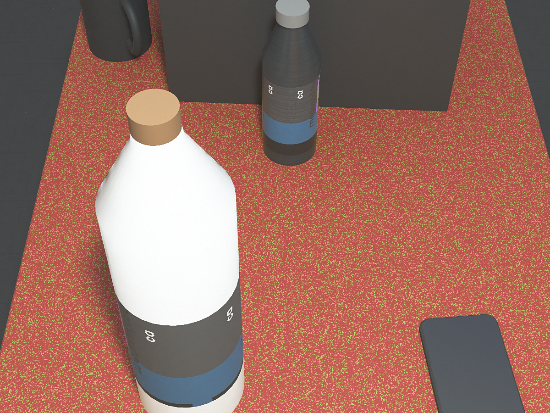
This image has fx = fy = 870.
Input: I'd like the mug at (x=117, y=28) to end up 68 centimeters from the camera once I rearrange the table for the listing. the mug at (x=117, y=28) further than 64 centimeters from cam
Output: yes
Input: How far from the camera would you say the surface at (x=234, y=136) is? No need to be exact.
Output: Its depth is about 91 centimeters.
